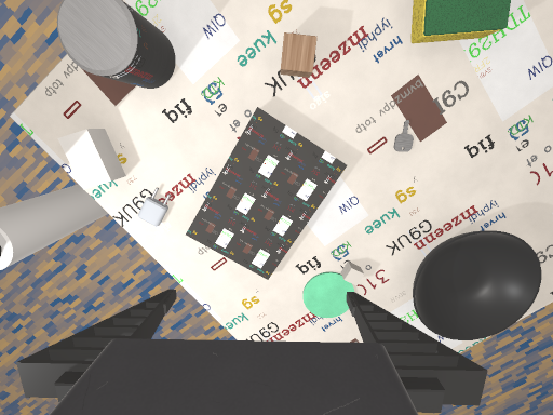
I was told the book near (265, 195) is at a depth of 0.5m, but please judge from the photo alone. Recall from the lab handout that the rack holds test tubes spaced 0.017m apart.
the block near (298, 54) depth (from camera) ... 0.32m.
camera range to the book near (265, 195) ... 0.39m.
